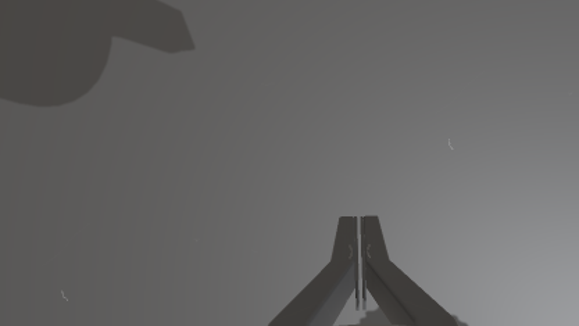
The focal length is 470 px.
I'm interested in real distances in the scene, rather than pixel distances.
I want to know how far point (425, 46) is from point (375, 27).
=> 2.4 centimeters
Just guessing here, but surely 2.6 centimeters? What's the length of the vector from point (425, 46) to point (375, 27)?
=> 2.4 centimeters
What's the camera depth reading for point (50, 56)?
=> 20.2 centimeters
